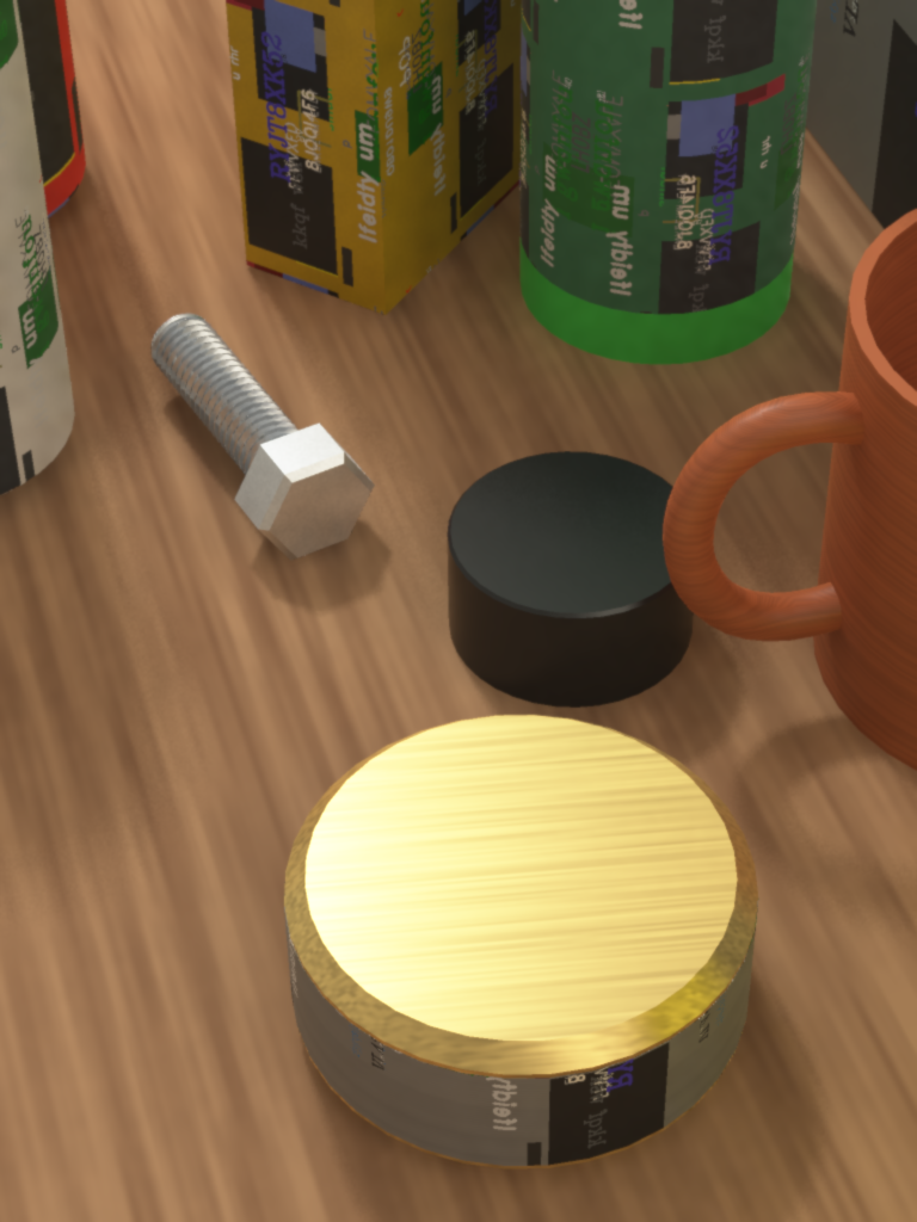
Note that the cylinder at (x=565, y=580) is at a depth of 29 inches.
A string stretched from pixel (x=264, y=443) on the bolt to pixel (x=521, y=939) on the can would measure 8 inches.
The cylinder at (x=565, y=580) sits 29 inches from the camera.
